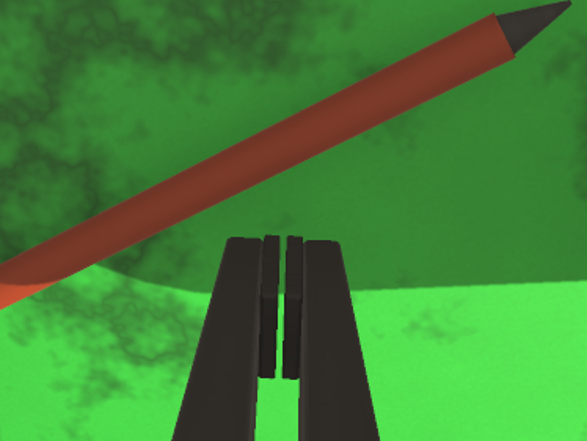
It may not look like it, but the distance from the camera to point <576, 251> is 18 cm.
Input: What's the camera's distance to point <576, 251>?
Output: 18 cm.
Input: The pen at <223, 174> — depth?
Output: 16.6 cm.
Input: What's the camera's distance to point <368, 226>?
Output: 18 cm.
